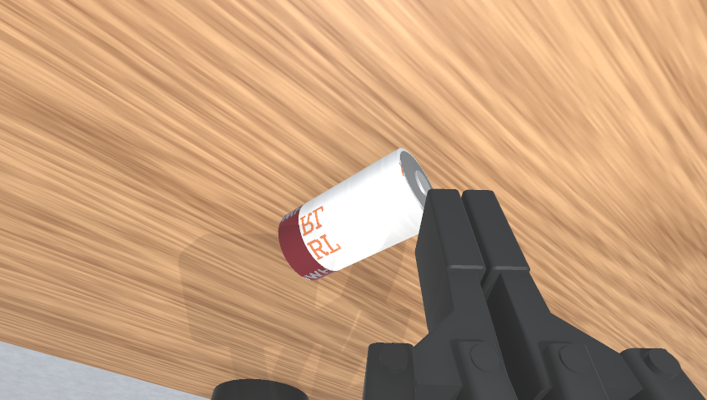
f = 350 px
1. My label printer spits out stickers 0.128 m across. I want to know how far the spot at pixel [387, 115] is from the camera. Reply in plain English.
Seen from the camera, the spot at pixel [387, 115] lies at a depth of 0.135 m.
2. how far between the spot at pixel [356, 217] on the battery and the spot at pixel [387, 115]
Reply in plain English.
Between the spot at pixel [356, 217] on the battery and the spot at pixel [387, 115], the distance is 0.041 m.
